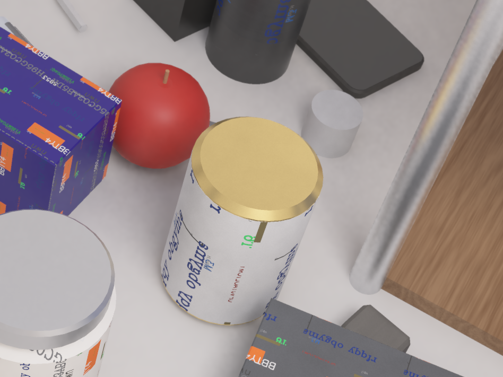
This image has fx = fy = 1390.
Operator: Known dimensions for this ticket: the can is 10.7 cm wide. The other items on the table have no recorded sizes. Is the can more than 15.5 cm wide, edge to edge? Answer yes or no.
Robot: no
